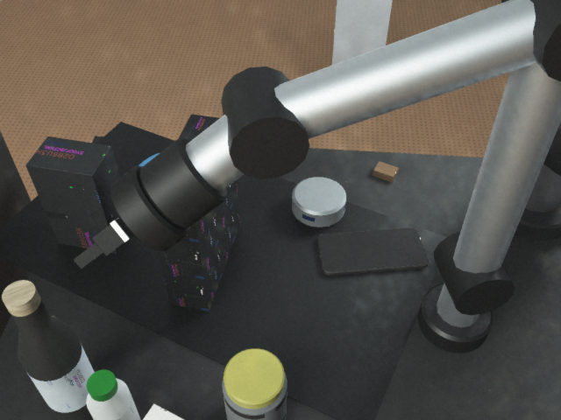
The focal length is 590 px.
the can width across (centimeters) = 8.2
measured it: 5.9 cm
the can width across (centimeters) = 5.9
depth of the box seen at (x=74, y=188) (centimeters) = 56.2
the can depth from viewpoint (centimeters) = 64.6
